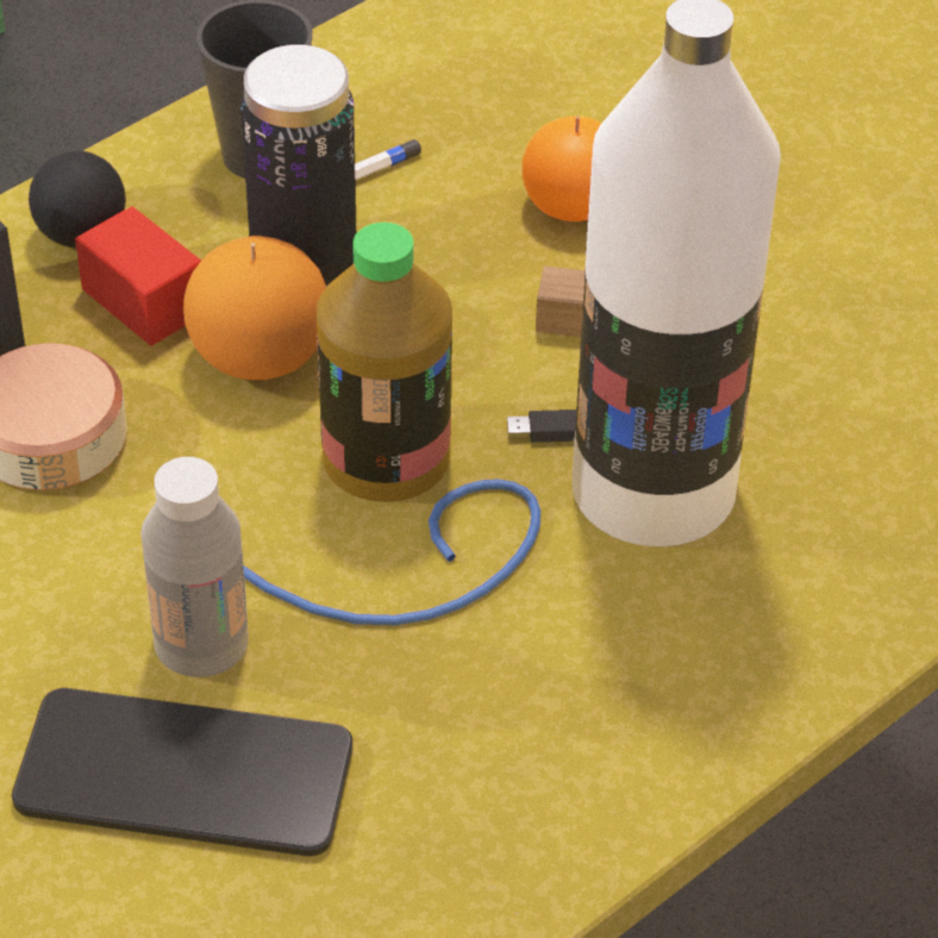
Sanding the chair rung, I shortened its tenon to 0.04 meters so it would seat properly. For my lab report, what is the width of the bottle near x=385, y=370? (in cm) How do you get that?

Depth ~ 133.9 cm
Edges: (318, 362), (451, 362)
Span in the image = 451 - 318 = 133 px
Focal length ~ 2610 px
Real span = depth * span in the image / focal length = 133.9 * 133 / 2610 = 6.8 cm
